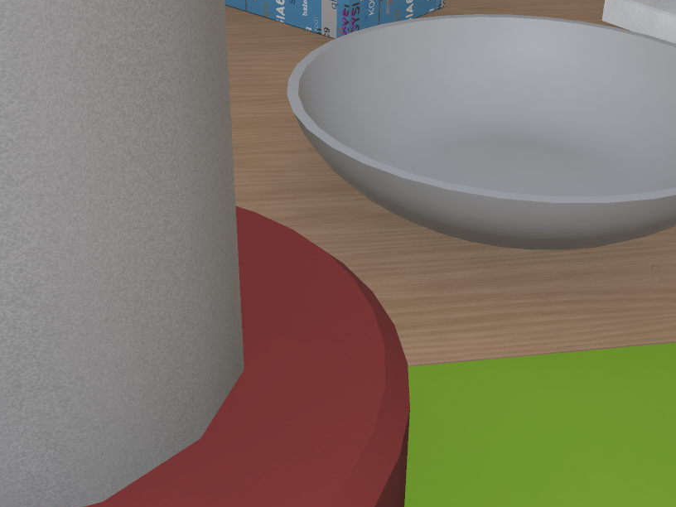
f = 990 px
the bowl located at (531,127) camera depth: 0.313 m.
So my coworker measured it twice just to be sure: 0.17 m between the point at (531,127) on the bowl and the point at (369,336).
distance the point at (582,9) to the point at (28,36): 0.378 m.
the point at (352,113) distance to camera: 0.3 m.
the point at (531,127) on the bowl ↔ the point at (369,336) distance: 0.17 m.
